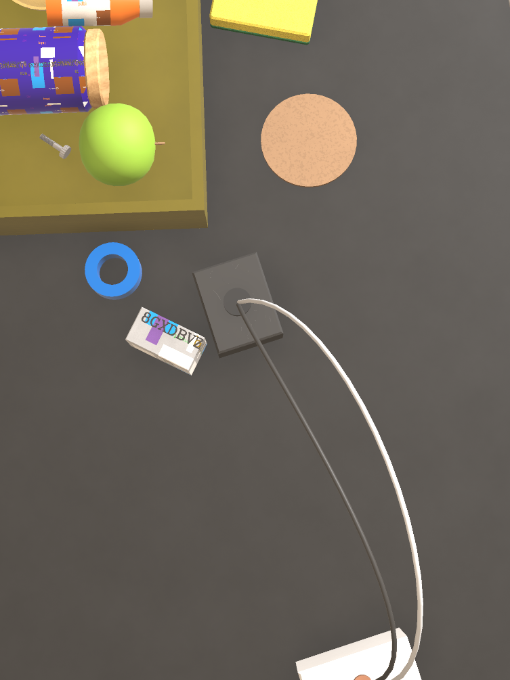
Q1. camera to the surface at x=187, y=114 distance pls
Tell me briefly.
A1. Around 1121 mm.

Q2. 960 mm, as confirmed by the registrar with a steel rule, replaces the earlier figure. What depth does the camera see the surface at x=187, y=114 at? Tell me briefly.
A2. The depth is 960 mm.

